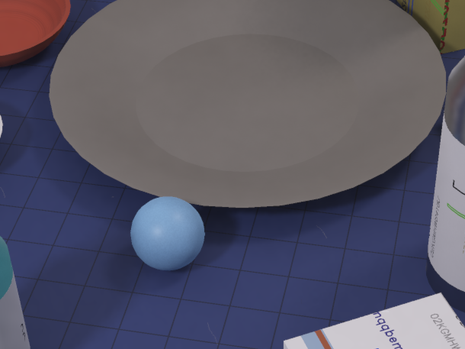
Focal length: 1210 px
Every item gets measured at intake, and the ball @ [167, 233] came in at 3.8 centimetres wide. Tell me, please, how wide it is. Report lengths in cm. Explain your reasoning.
True size = 3.8 cm (from the question)
No estimate is needed, so the answer is 3.8 cm.
